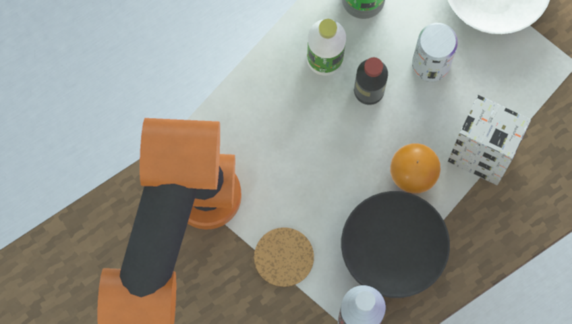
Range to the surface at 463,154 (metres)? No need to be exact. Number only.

2.5

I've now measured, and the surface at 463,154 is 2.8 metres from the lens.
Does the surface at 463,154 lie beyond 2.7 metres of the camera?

yes

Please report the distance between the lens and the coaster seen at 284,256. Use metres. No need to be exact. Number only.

2.8

